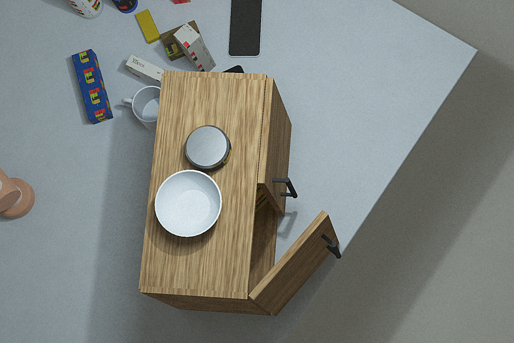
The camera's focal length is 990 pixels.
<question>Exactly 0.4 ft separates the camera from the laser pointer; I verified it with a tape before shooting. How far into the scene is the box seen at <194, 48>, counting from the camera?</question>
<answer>About 7 ft.</answer>
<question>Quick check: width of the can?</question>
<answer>About 0.3 ft.</answer>
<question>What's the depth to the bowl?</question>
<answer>About 6.1 ft.</answer>
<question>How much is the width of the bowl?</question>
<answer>About 0.4 ft.</answer>
